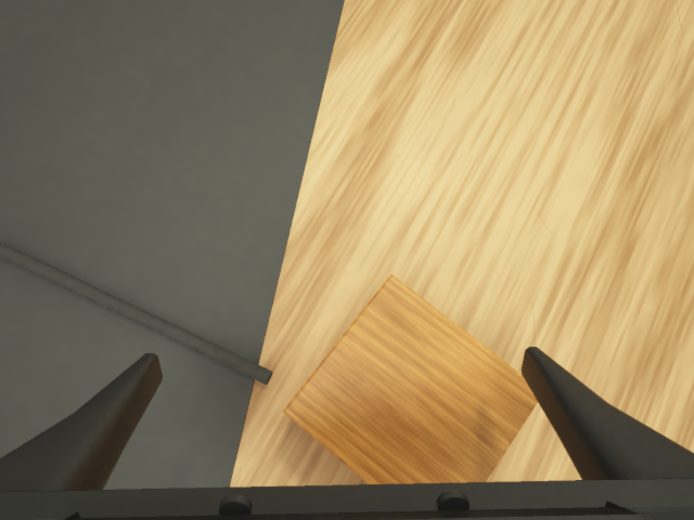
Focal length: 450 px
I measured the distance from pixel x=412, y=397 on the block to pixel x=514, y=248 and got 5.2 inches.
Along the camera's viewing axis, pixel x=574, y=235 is 10.8 inches out.
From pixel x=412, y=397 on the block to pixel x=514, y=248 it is 5.2 inches.
